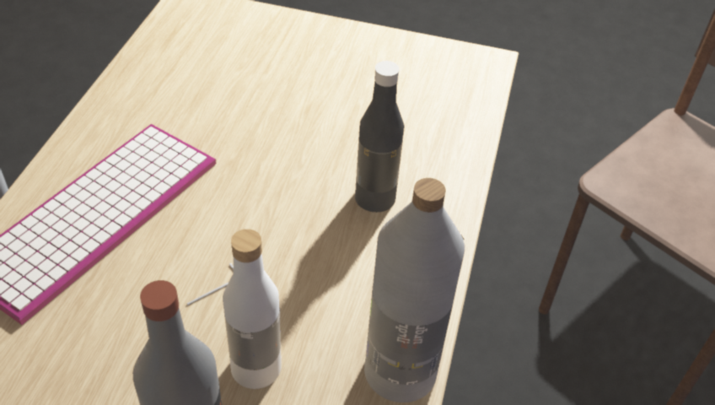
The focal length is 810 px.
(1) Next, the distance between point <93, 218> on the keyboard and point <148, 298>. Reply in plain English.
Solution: Measured in 3D, the distance from point <93, 218> on the keyboard to point <148, 298> is 47.6 cm.
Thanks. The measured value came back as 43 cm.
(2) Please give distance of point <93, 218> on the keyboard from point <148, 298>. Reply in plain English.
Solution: Point <93, 218> on the keyboard and point <148, 298> are 43 cm apart.
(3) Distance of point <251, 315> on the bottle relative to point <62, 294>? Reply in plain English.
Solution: In the real scene, point <251, 315> on the bottle and point <62, 294> are separated by 28.9 cm, point to point.
